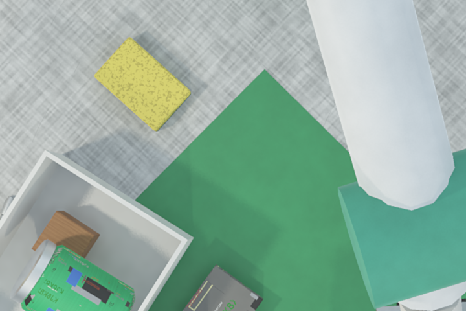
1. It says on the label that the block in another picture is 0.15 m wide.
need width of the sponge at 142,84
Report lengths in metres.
0.07 m.
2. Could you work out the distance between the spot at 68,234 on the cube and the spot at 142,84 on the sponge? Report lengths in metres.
0.21 m.
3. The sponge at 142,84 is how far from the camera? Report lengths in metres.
1.65 m.
